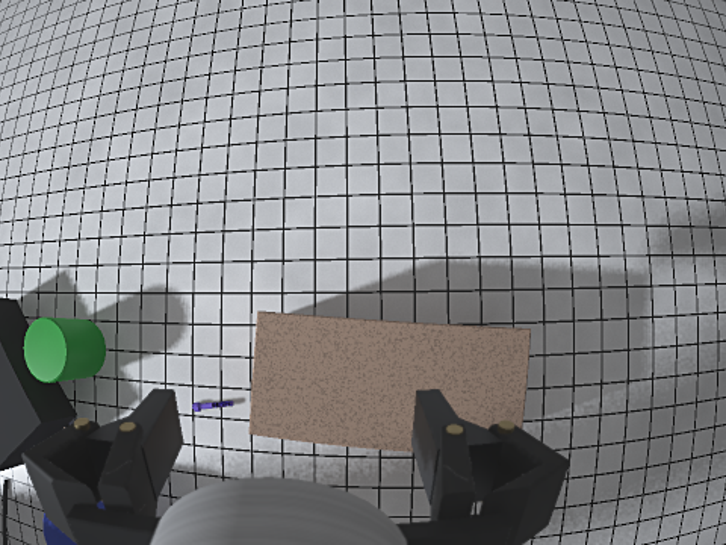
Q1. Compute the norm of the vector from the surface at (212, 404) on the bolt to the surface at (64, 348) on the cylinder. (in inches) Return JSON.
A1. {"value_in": 4}

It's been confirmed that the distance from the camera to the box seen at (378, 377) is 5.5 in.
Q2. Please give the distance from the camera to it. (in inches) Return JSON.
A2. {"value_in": 5.5}

